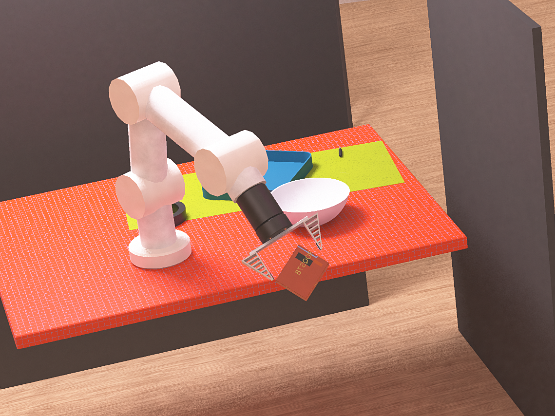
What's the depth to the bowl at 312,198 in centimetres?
457 cm.
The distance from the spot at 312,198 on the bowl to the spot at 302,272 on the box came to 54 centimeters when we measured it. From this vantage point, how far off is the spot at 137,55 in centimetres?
503 cm.
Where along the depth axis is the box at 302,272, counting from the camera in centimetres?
405 cm.
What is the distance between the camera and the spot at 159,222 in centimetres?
437 cm.
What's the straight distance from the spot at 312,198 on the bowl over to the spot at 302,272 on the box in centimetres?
54 cm.
